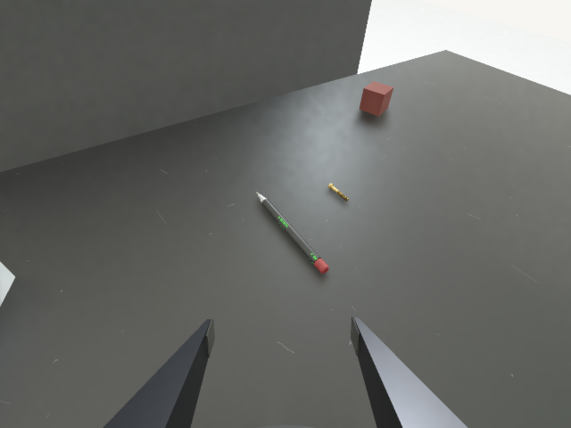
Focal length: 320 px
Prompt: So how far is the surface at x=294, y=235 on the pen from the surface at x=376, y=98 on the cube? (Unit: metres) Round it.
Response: 0.29 m

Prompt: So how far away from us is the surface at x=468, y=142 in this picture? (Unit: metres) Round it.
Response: 0.45 m

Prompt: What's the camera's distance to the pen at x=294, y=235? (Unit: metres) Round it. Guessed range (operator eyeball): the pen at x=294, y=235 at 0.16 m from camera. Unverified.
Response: 0.3 m

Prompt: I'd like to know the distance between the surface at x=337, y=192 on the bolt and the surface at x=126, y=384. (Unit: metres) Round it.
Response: 0.26 m

